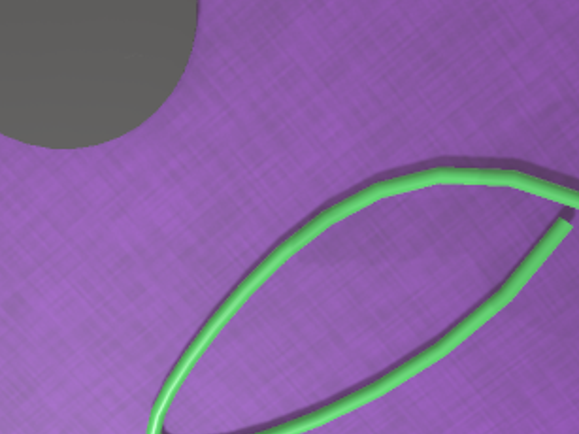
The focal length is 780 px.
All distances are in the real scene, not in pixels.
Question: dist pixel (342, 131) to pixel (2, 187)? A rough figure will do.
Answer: approximately 12cm

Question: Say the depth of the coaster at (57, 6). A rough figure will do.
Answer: approximately 26cm

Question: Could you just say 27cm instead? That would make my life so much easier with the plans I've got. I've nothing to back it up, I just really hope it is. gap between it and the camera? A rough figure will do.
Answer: approximately 26cm

